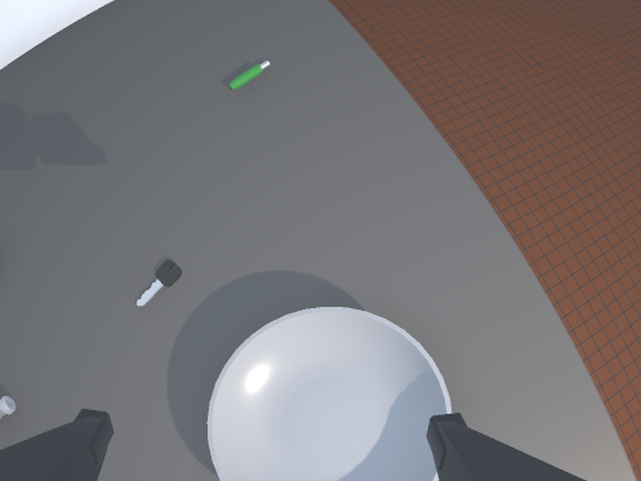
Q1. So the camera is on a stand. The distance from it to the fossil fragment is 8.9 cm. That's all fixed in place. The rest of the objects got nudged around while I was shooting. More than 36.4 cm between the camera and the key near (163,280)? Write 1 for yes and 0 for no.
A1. 0

